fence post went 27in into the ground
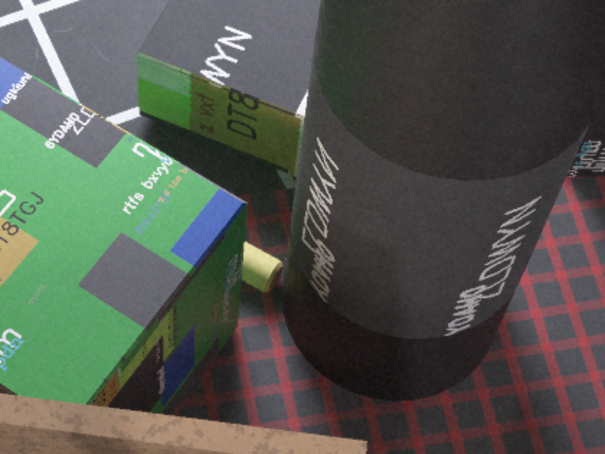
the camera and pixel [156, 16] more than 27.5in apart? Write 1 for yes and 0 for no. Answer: 0
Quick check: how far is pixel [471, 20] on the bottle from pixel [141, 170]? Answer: 4.3in
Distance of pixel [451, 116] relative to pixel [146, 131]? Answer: 6.9in
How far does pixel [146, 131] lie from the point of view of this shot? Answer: 16.9in
